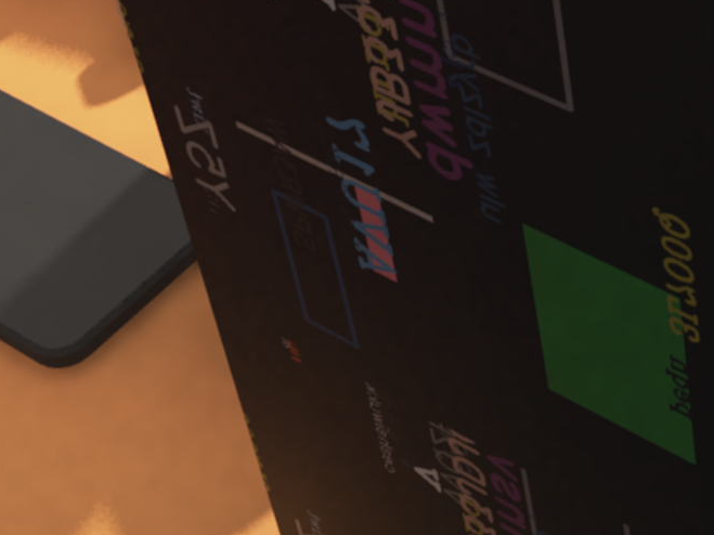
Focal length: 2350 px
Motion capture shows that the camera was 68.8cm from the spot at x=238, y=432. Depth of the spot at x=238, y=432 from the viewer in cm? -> The depth is 68.8cm.
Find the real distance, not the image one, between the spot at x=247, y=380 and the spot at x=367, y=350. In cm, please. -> It comes to 6.2cm.
